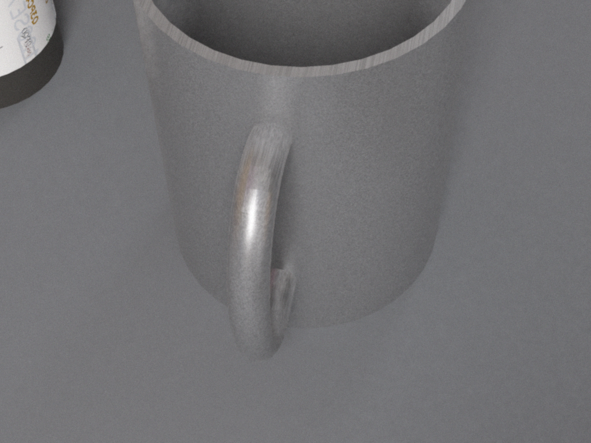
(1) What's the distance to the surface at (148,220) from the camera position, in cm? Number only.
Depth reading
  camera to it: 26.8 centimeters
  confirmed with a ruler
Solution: 26.8
